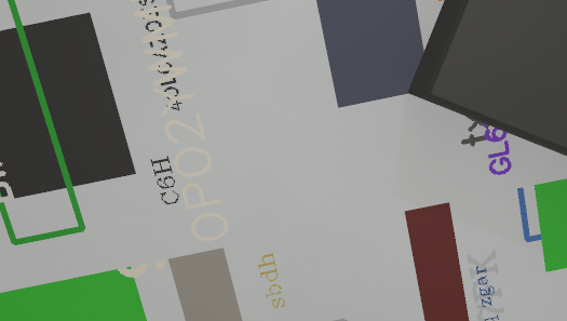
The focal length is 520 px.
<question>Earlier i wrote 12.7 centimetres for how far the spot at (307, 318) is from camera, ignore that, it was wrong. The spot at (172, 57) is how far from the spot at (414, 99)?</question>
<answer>The distance is about 6.2 centimetres.</answer>
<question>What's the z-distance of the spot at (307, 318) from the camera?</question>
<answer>14.5 centimetres, roughly.</answer>
